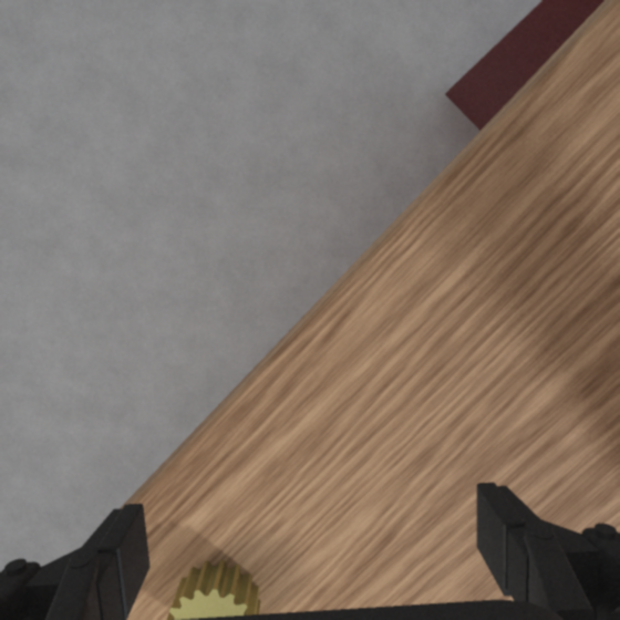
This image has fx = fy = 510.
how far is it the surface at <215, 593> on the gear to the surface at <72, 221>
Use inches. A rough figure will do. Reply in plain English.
About 38 in apart.

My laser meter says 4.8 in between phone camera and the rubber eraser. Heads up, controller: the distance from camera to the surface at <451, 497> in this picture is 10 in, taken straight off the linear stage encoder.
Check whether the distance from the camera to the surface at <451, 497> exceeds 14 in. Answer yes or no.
No.

